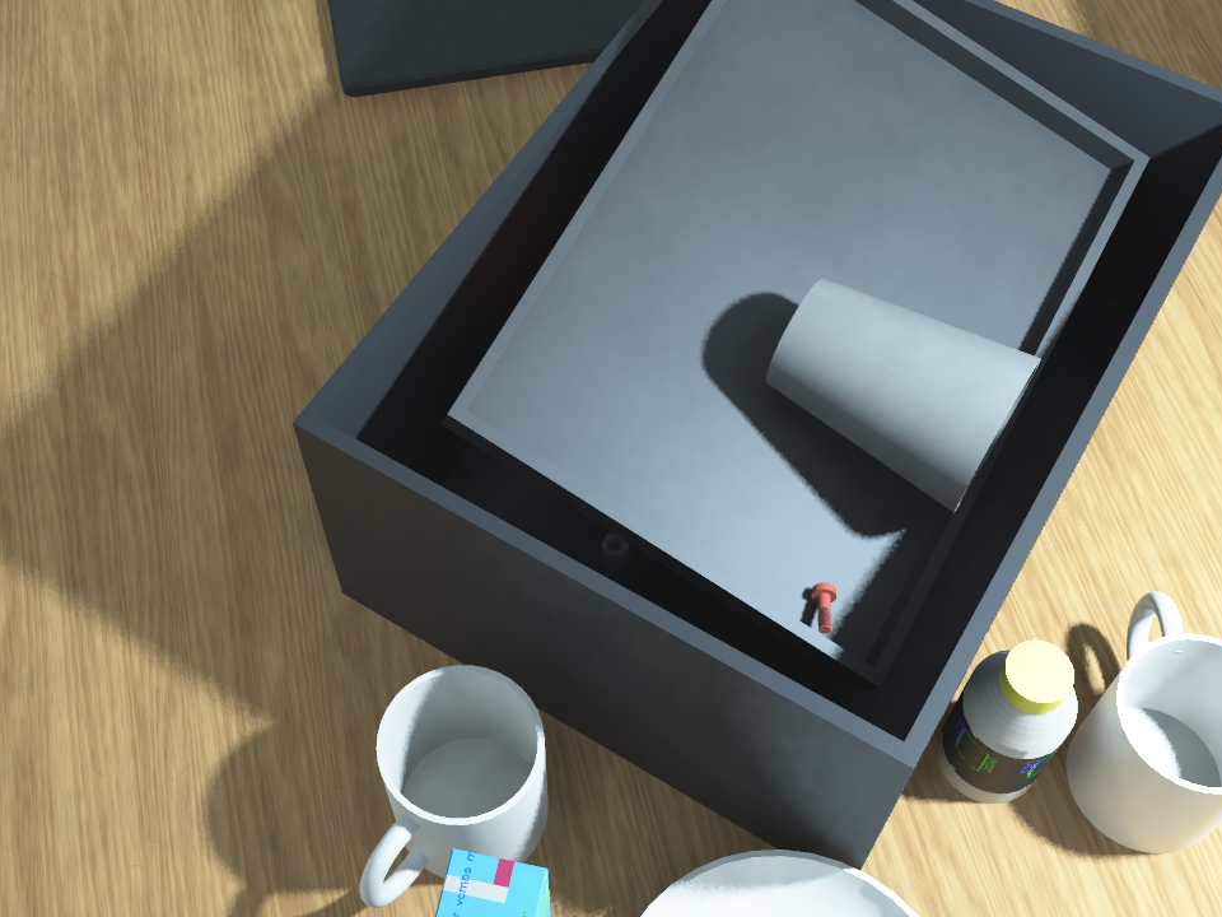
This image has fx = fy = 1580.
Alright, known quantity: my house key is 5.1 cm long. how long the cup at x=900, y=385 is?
10.4 cm
